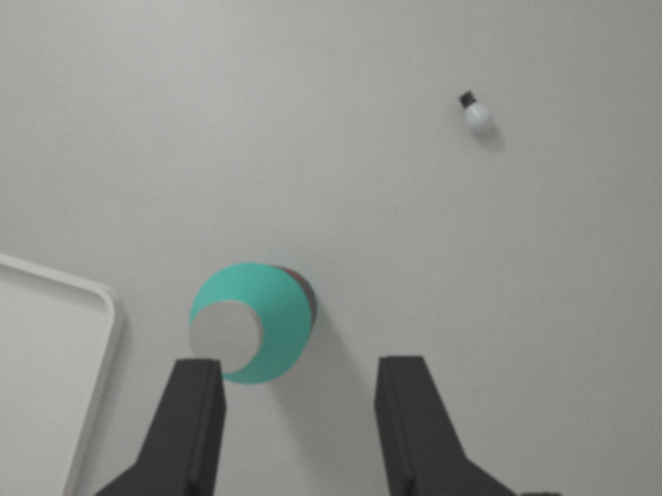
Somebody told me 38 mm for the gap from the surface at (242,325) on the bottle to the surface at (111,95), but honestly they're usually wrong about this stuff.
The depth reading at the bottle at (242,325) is 189 mm.
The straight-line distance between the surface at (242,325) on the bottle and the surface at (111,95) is 303 mm.
